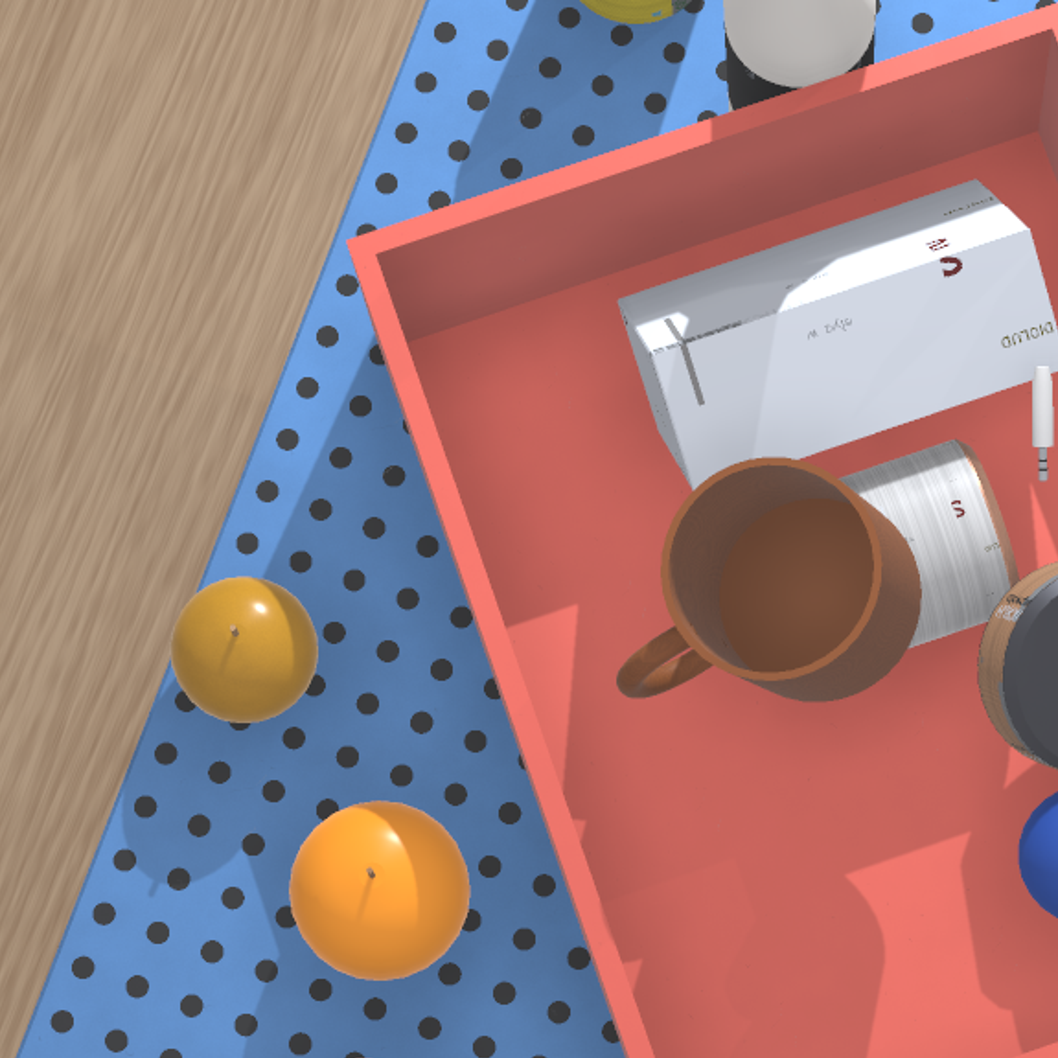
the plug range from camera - 181 centimetres
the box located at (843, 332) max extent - 16 centimetres
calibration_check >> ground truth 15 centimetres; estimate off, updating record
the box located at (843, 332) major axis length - 15 centimetres
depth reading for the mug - 165 centimetres
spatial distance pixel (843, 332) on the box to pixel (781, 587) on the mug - 9 centimetres
